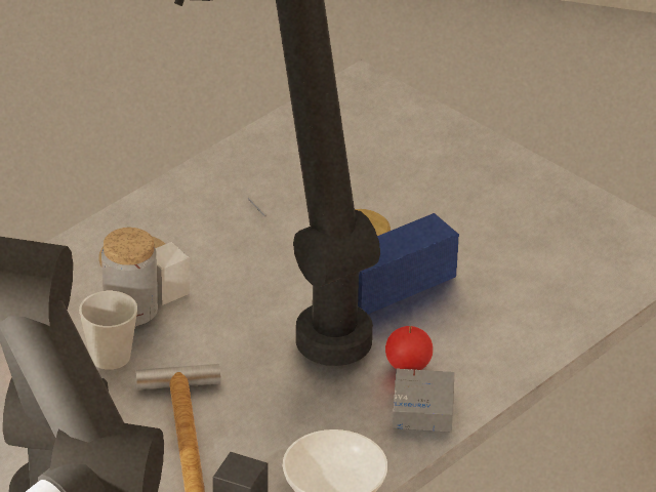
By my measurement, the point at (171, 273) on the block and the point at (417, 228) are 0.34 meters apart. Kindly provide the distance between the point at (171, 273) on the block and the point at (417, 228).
0.34 meters

